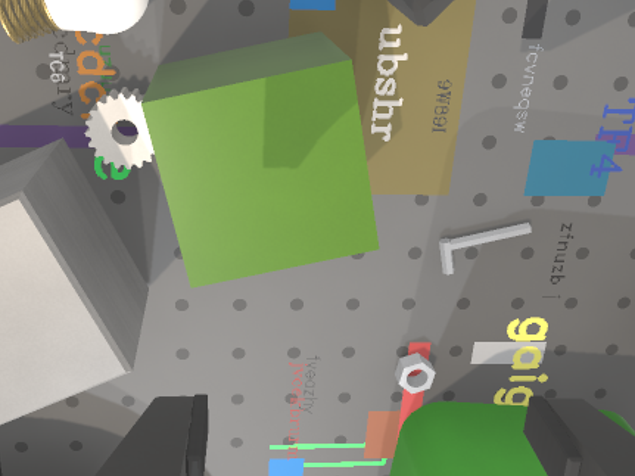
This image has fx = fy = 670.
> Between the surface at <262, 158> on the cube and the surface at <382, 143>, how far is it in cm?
7 centimetres
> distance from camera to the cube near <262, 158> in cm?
17 centimetres
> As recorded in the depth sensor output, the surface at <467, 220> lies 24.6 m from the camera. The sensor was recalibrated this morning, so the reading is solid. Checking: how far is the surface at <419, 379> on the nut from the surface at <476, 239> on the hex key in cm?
6.3 centimetres
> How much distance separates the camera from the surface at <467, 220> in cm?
That 24.6 m doesn't fit this picture. I'd estimate 24.6 centimetres.
